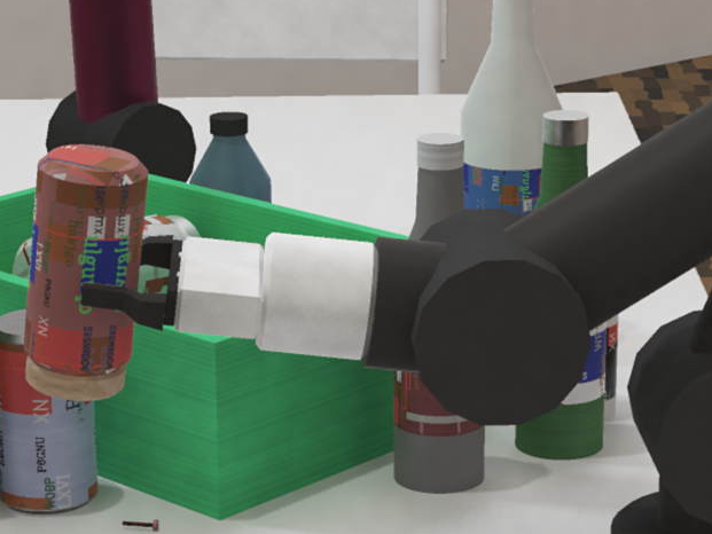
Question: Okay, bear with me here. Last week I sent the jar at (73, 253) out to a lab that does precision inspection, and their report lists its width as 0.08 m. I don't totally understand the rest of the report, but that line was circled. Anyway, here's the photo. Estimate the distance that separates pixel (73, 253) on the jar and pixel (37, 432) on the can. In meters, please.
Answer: 0.3 m

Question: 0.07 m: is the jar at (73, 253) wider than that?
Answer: yes

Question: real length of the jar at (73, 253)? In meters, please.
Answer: 0.19 m

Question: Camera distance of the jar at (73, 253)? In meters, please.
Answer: 1.78 m

